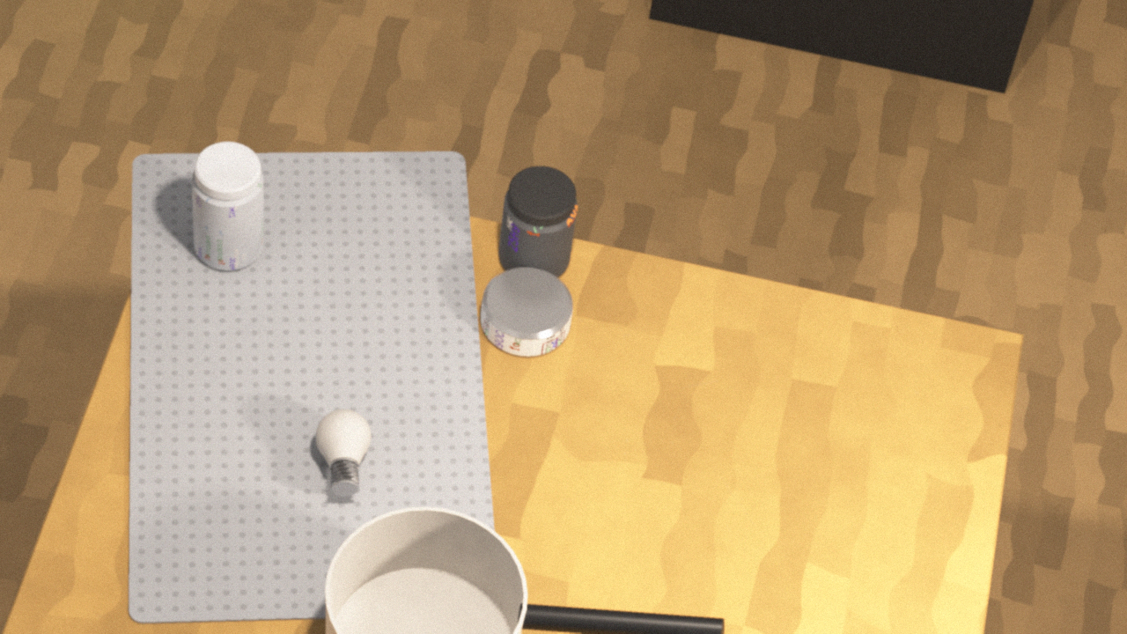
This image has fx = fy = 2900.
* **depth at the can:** 270cm
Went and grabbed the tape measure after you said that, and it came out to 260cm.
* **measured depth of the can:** 260cm
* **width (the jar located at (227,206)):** 6cm
